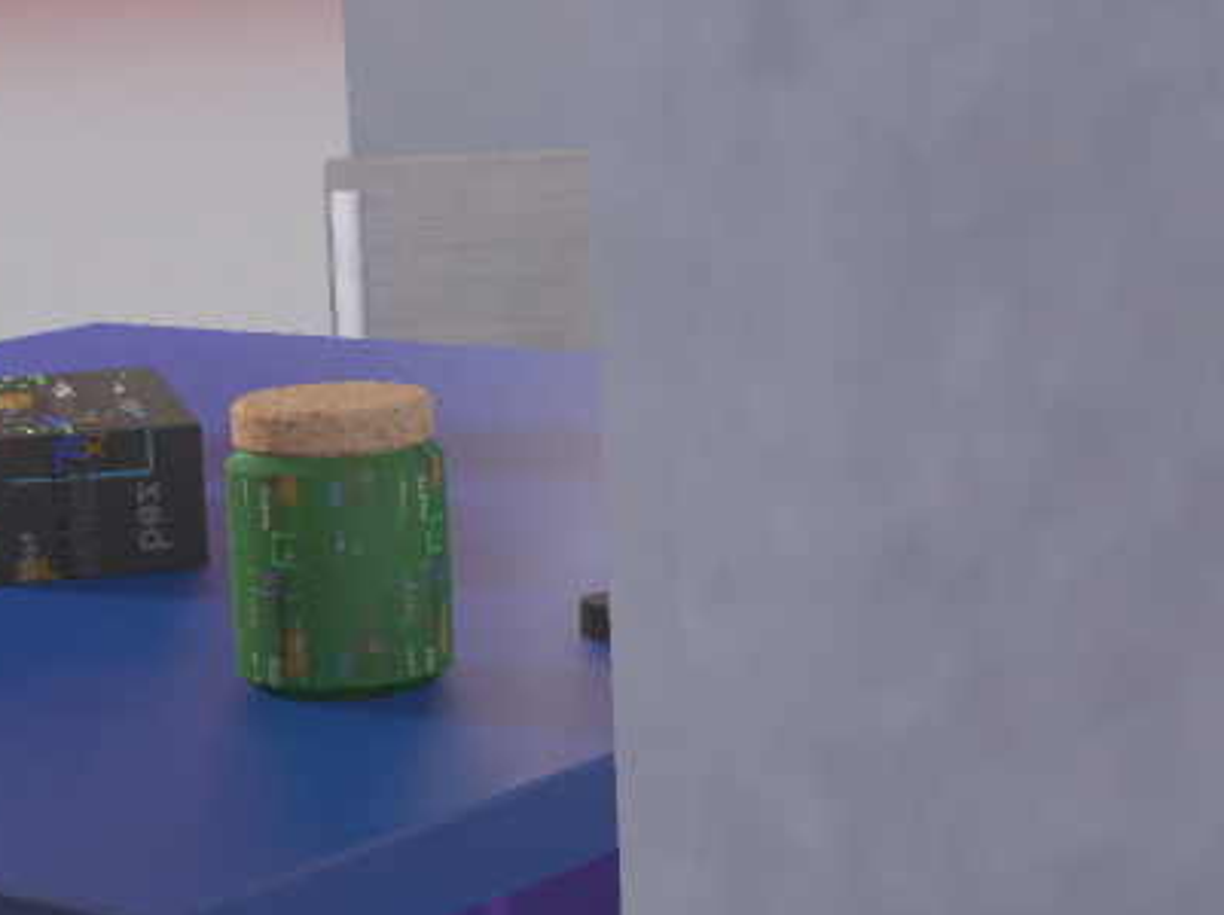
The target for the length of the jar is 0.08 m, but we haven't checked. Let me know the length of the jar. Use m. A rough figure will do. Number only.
0.1

